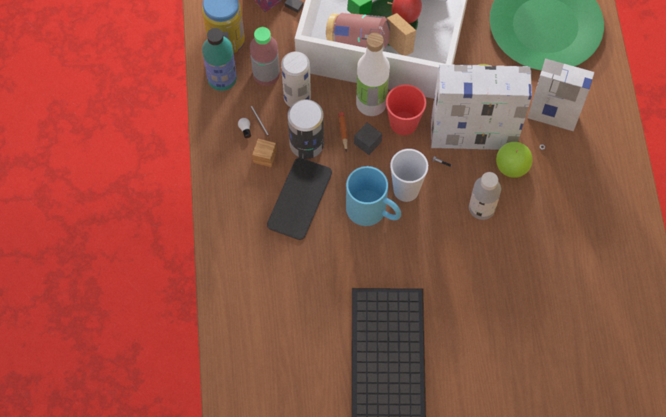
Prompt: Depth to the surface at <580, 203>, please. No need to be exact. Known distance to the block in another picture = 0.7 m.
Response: 2.3 m

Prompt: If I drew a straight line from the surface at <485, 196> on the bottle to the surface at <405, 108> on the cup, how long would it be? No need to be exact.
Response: 0.3 m

